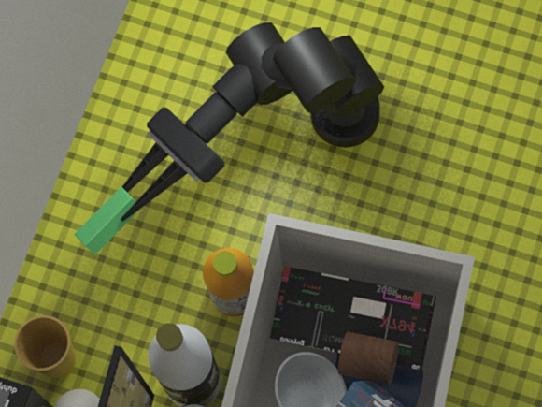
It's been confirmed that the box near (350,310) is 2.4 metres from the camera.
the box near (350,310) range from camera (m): 2.4
